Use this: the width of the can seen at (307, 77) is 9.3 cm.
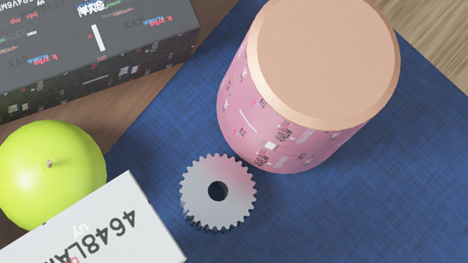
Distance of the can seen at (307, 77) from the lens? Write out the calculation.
Physical span = 9.3 cm, as given
Opposite edges: (251, 25), (357, 130)
Span in the image = √((357 - 251)² + (130 - 25)²) = 149 px
Focal length ≈ 1120 px
Distance from the camera = focal length × physical span / span in the image = 1120 × 9.3 / 149 = 69.9 cm
